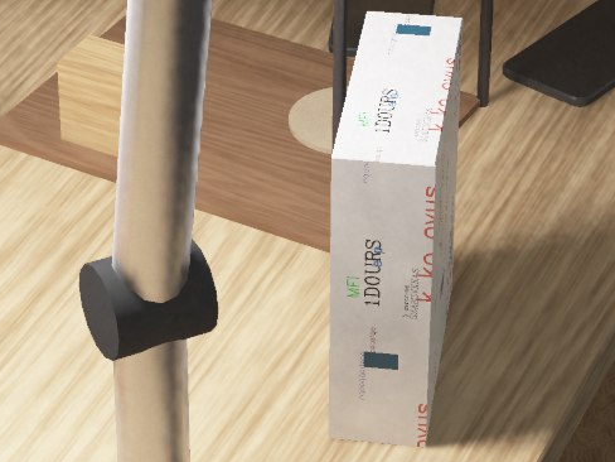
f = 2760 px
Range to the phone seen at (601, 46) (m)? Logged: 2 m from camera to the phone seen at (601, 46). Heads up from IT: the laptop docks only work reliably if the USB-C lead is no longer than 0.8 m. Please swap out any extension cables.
2 m
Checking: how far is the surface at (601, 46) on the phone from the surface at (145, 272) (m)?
0.7 m
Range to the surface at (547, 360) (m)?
1.7 m
